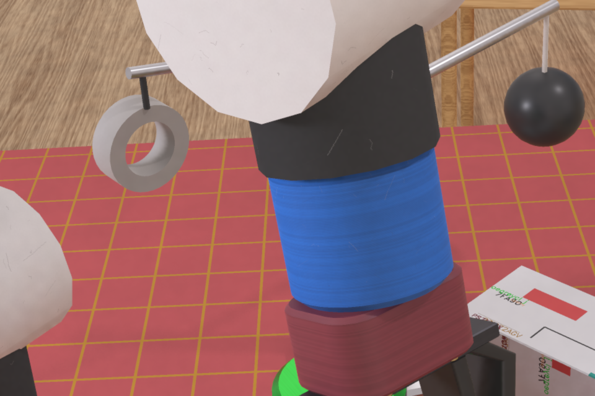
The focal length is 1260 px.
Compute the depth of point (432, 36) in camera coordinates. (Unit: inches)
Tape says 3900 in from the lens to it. Roughly 125 in. The 3900 in figure must have the wrong number or unit.
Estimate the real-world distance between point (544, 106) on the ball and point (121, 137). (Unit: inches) 12.8 in.
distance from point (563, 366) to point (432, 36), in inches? 98.3 in.
